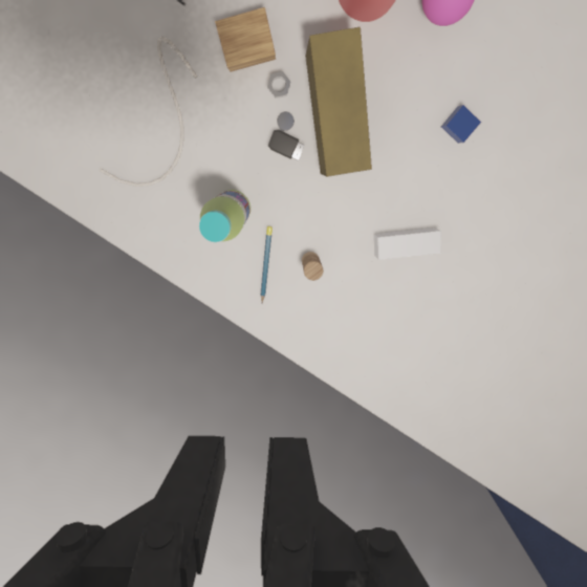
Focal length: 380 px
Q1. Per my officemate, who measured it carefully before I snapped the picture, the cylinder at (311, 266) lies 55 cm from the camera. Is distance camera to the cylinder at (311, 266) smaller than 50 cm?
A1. No.

